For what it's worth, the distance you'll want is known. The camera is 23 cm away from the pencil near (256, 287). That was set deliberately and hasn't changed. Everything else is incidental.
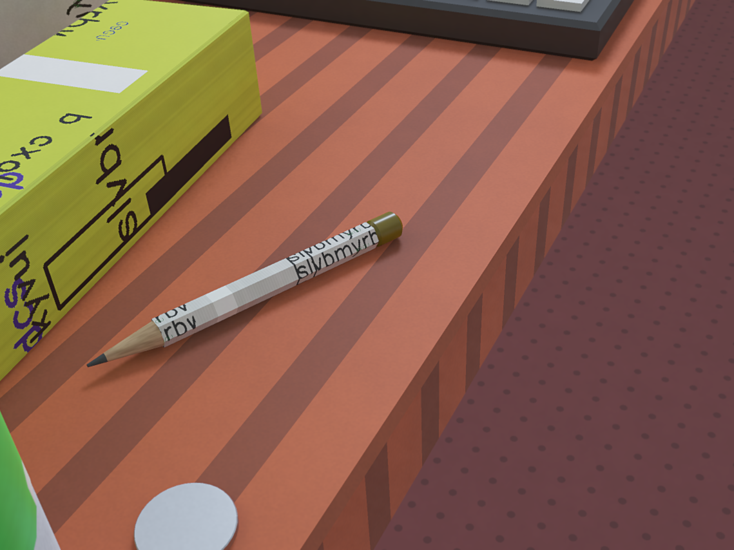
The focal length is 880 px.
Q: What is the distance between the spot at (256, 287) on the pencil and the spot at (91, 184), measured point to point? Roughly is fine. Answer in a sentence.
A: It comes to 5 cm.
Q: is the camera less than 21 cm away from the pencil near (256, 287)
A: no
